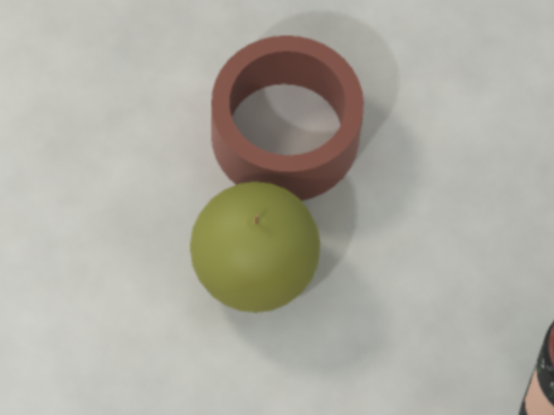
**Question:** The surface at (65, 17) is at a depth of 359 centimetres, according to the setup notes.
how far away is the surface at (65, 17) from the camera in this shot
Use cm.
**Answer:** 359

